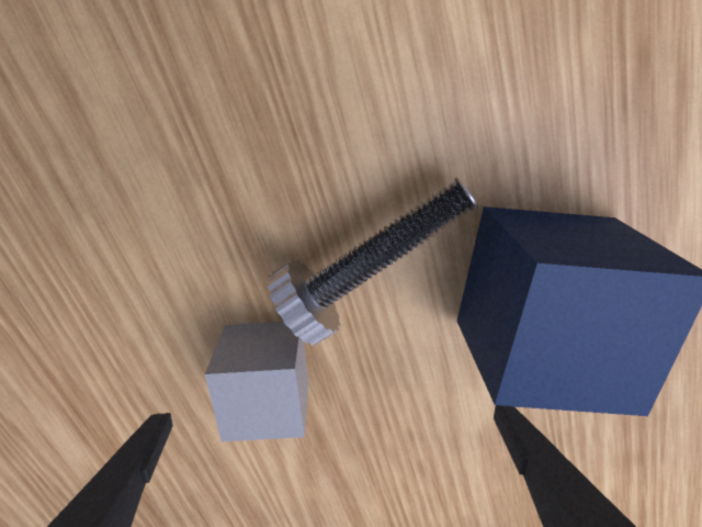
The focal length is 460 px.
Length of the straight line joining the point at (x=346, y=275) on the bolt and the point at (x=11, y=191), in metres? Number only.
0.155
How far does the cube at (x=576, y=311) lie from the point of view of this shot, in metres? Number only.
0.164
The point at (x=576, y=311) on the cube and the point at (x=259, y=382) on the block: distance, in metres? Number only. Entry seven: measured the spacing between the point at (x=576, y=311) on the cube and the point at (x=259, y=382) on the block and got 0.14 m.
0.14
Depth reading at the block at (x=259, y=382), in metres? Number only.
0.217
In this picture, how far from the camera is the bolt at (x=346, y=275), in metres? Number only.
0.212
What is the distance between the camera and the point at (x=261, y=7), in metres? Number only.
0.189
